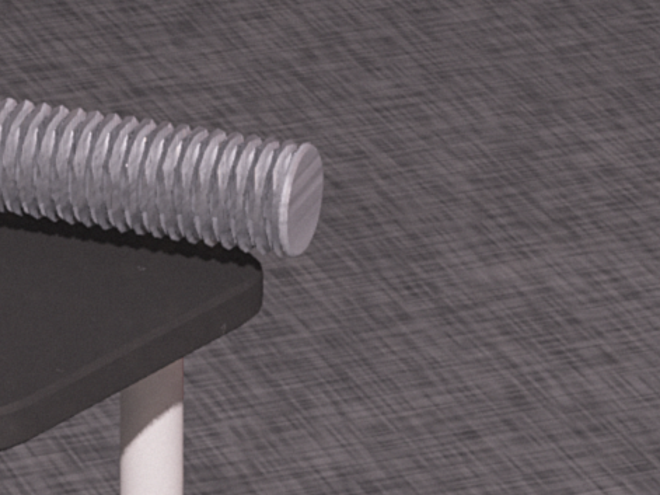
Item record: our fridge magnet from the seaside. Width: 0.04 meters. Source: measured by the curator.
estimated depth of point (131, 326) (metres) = 0.8
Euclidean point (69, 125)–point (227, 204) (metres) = 0.03
